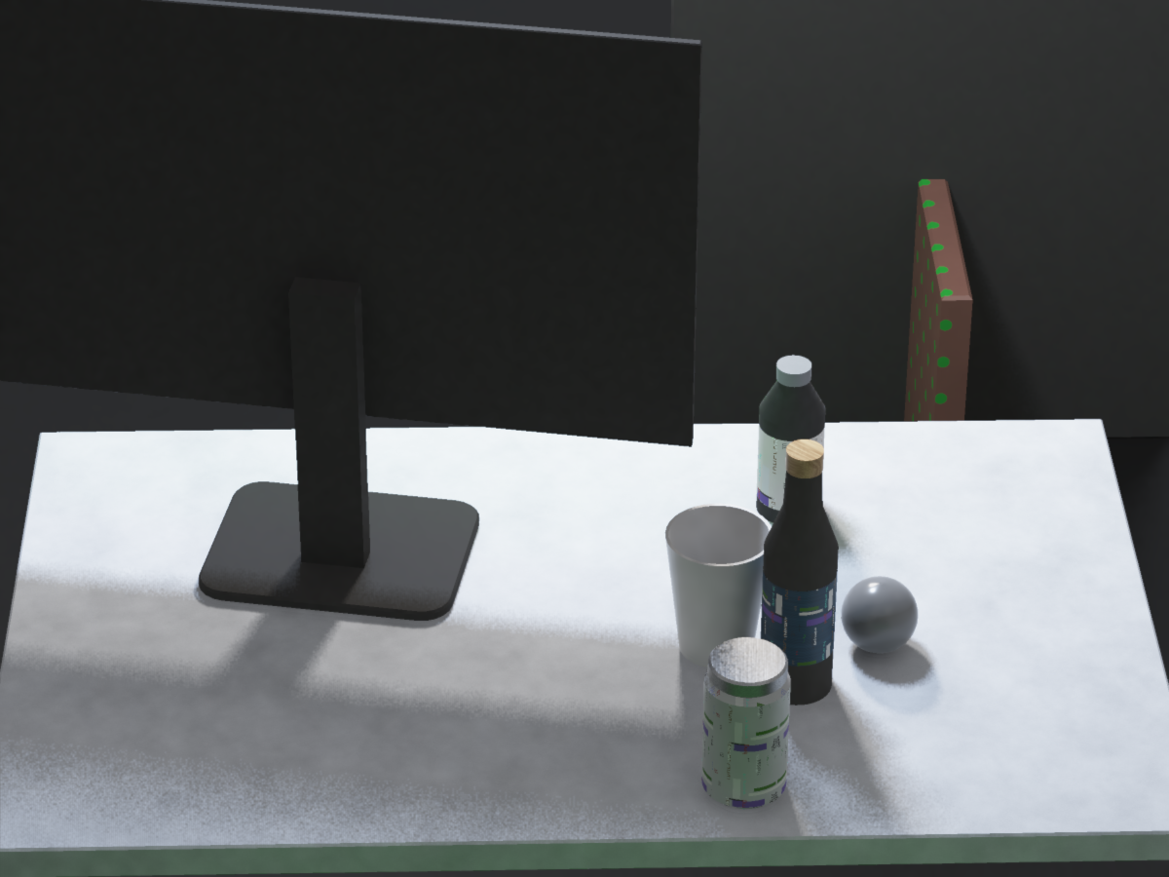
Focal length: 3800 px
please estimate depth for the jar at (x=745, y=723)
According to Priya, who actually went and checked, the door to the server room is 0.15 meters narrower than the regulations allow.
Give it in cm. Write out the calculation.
Physical size ≈ 13.6 cm
Opposite edges: (742, 808), (749, 638)
Size in pixels = √((749 − 742)² + (808 − 638)²) = 170 px
Depth = focal length × physical size ÷ size in pixels = 3800 × 13.6 ÷ 170 = 304.0 cm
